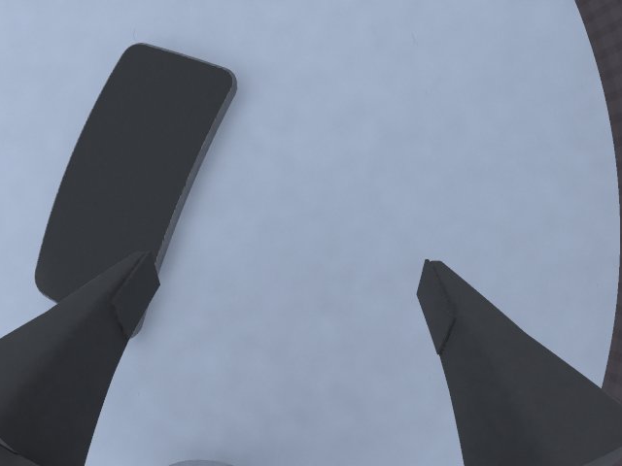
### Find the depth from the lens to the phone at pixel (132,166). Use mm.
147

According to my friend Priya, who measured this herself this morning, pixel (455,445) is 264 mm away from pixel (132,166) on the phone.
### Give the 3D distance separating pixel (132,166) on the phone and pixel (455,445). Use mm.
264

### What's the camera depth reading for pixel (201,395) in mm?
160

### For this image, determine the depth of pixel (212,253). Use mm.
161

